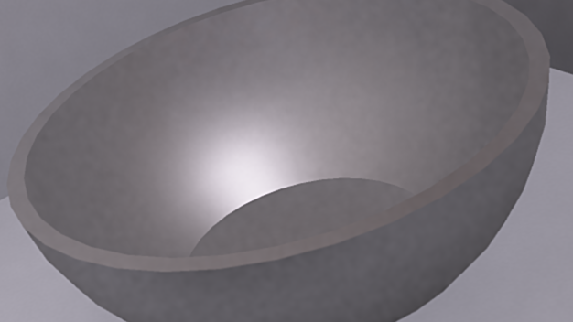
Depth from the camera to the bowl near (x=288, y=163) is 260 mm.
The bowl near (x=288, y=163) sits 260 mm from the camera.
